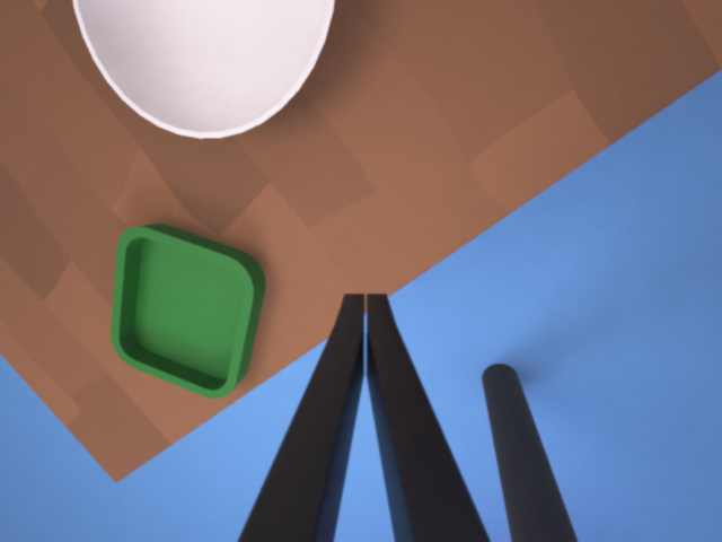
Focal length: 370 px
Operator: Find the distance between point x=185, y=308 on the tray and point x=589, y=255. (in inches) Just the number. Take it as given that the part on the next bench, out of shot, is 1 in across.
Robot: 34
